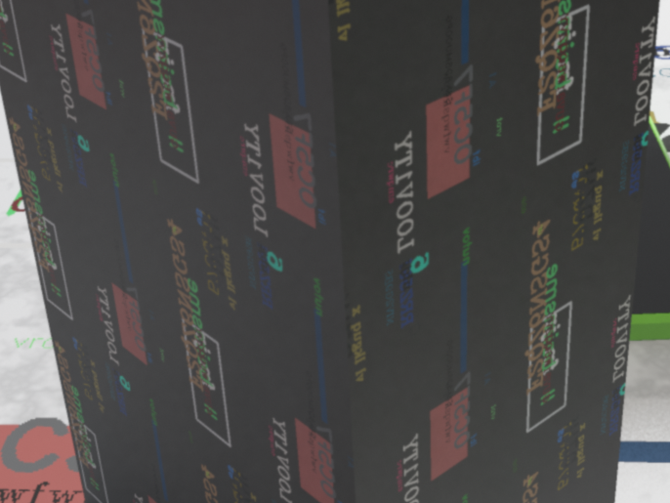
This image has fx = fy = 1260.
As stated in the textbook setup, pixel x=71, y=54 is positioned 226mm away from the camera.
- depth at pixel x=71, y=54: 226mm
